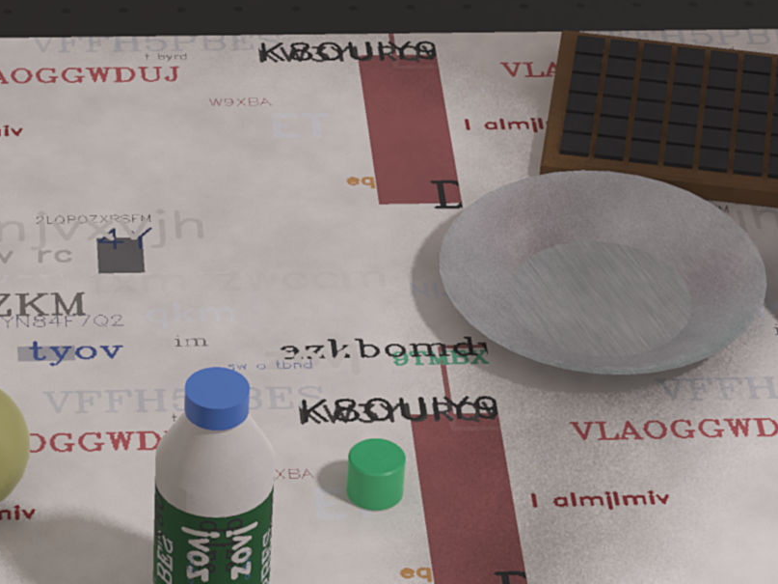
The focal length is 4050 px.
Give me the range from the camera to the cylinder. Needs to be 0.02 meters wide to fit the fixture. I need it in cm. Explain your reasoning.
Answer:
Physical size ≈ 2.8 cm
Opposite edges: (347, 472), (403, 476)
Size in pixels = sqrt((403 - 347)^2 + (476 - 472)^2) = 56 px
Depth = focal length * physical size / size in pixels = 4050 * 2.8 / 56 = 202.5 cm
